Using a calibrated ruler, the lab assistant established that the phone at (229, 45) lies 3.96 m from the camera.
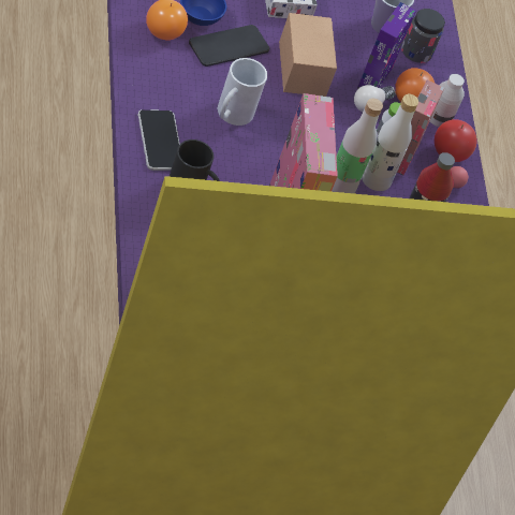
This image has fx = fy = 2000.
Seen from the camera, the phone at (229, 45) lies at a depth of 3.96 m.
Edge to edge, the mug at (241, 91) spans 0.07 m.
